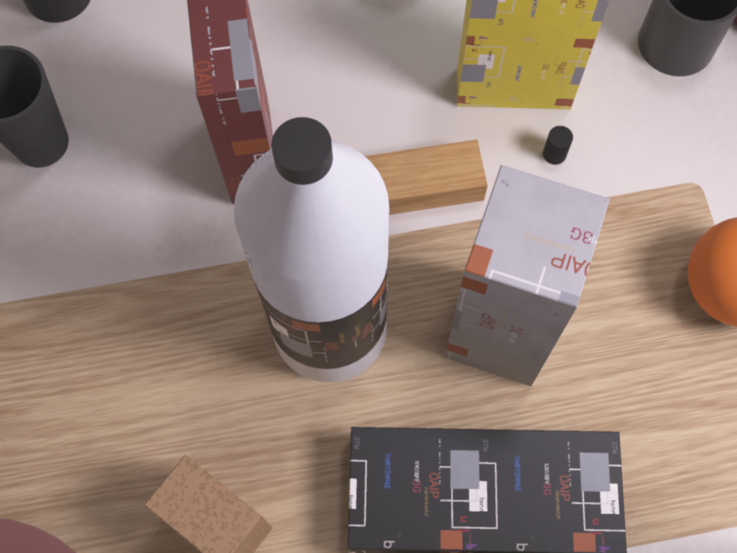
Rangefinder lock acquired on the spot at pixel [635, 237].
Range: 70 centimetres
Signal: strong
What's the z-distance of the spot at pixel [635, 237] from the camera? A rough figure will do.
70 centimetres
